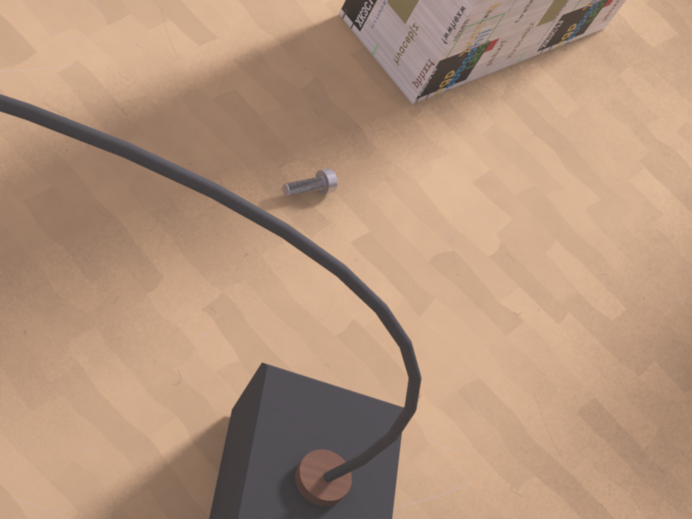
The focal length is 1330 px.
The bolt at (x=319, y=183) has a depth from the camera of 0.6 m.
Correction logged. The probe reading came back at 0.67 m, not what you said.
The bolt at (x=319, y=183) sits 0.67 m from the camera.
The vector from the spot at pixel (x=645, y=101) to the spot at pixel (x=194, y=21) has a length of 0.29 m.
